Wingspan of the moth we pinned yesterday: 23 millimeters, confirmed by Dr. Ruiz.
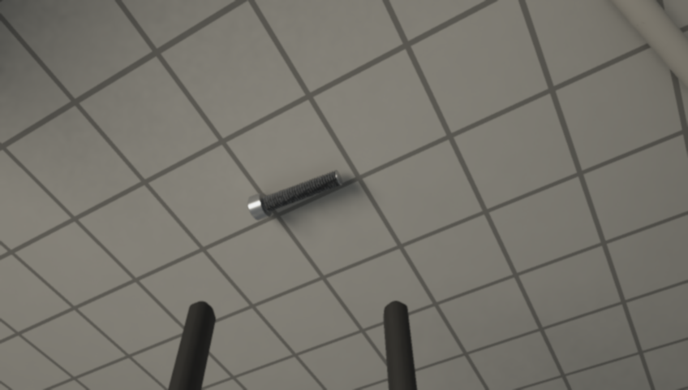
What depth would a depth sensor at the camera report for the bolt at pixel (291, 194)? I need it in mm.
approx. 175 millimeters
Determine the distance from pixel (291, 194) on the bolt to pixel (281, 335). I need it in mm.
approx. 80 millimeters
